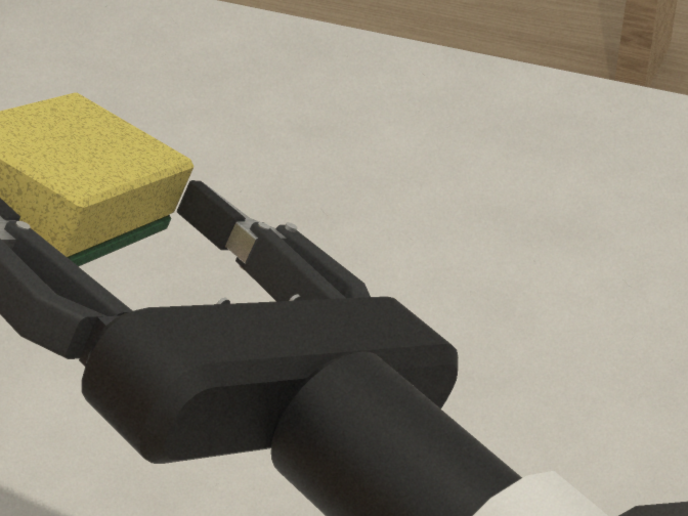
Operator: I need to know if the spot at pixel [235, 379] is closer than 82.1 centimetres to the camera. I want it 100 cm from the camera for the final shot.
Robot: yes
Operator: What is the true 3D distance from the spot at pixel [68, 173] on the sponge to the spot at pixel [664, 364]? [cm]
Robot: 45
